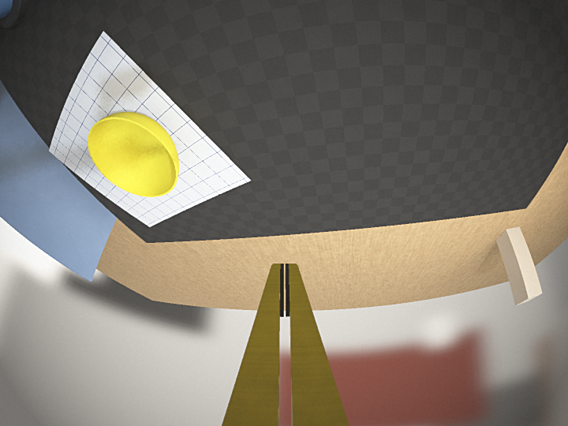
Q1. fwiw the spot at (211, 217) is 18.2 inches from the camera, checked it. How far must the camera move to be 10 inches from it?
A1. 8.2 inches

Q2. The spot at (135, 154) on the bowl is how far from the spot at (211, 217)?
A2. 7.8 inches

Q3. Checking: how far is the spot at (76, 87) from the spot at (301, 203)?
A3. 16.6 inches

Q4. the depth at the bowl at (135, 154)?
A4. 12.6 inches

